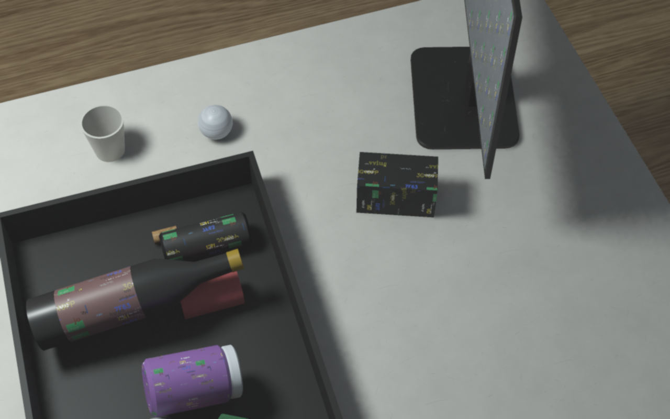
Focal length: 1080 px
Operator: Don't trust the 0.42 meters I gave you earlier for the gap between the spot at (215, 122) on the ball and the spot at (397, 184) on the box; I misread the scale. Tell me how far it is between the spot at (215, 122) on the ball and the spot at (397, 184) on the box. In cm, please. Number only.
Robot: 32
